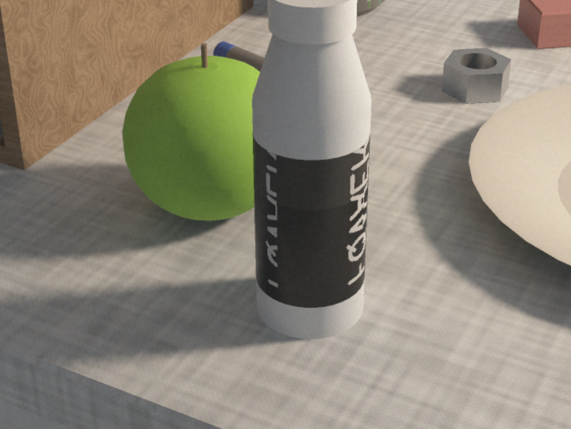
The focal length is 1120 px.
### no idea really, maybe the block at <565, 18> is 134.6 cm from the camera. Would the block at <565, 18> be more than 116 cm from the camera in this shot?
no

